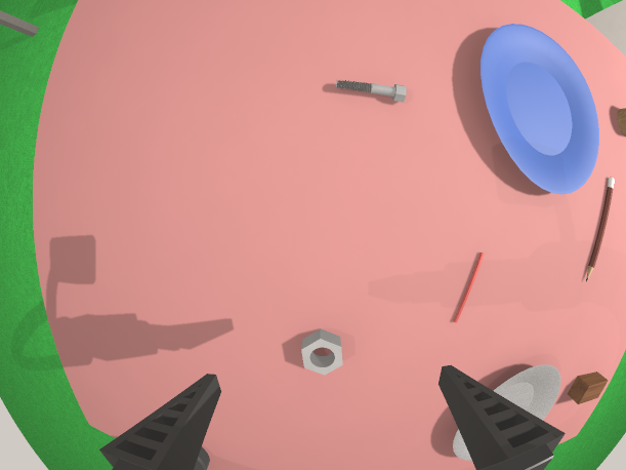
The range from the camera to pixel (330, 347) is 20 cm.
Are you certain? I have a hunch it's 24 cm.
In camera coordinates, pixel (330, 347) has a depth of 20 cm.
